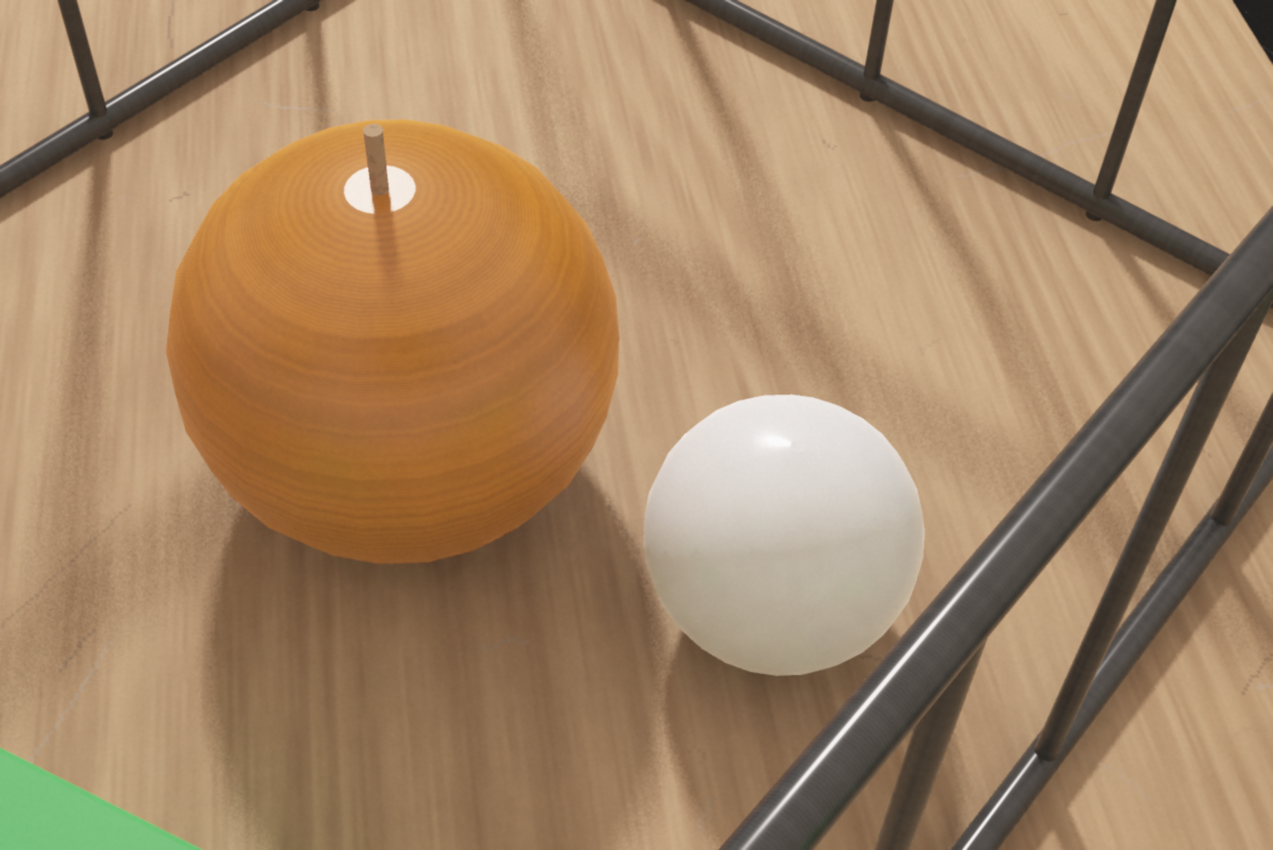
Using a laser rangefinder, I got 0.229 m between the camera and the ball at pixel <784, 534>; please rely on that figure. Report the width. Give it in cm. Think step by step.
Depth ≈ 22.9 cm (your figure)
Opposite edges: (643, 535), (924, 535)
Size in pixels = 924 - 643 = 281 px
Focal length ≈ 1660 px
Actual size = depth · size in pixels / focal length = 22.9 · 281 / 1660 = 3.9 cm
